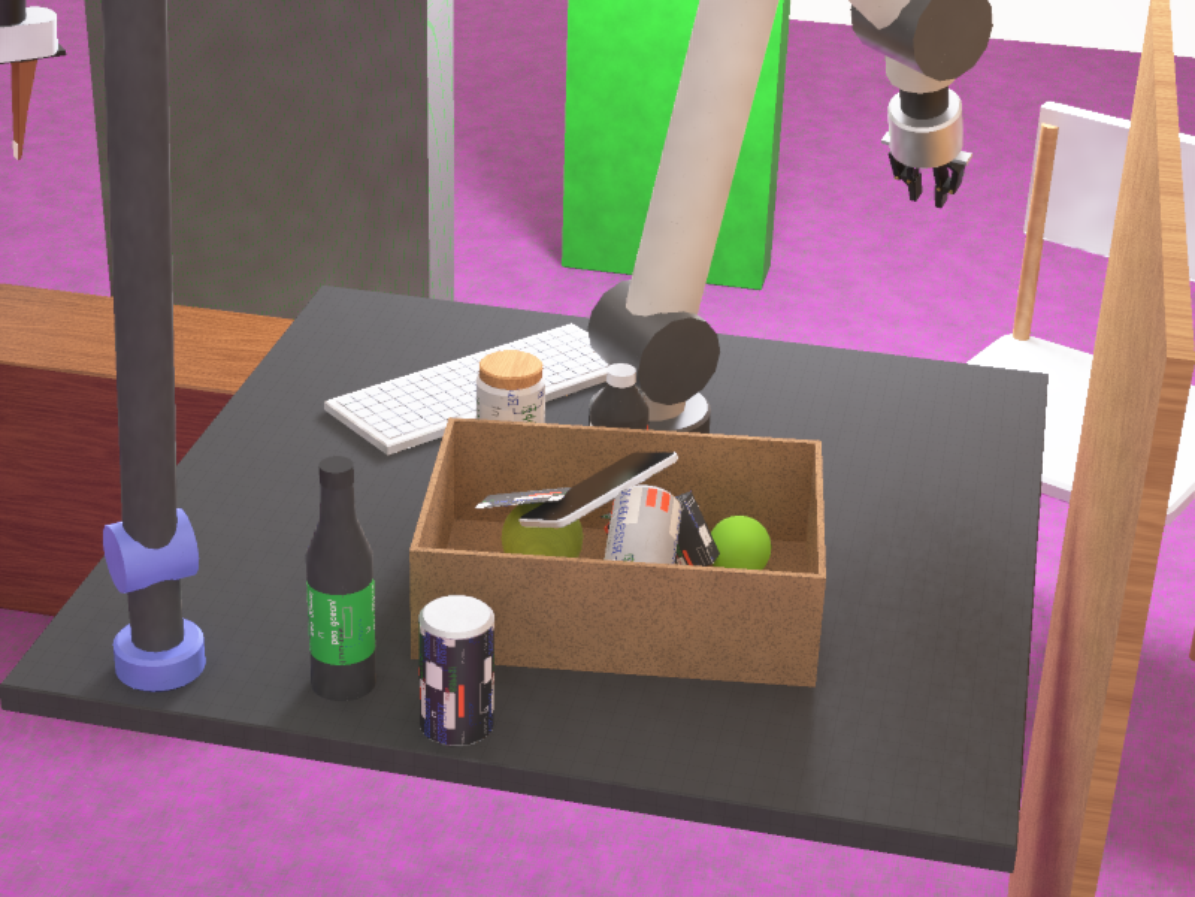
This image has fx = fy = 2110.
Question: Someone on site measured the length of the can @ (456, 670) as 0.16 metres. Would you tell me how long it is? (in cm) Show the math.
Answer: Actual size = 16.0 cm (your figure)
So the length is 16.0 cm.
